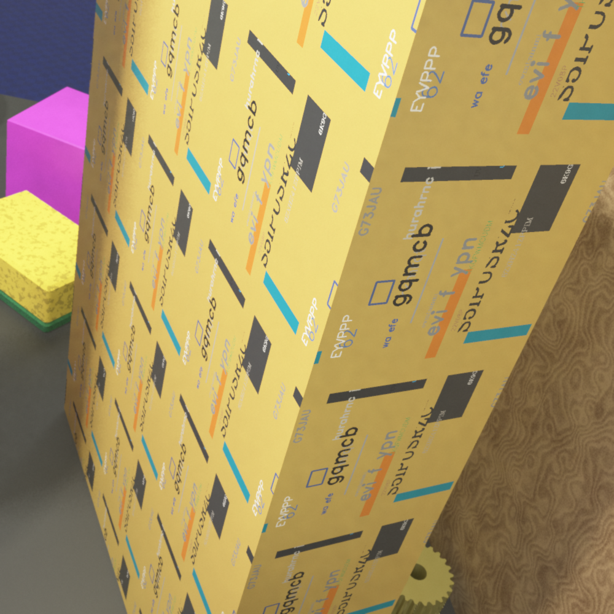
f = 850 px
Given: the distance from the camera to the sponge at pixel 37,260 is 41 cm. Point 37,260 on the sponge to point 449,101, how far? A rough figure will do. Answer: about 32 cm
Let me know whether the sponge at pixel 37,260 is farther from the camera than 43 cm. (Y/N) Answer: N
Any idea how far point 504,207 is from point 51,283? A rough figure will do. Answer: about 29 cm
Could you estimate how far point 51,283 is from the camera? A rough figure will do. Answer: about 40 cm
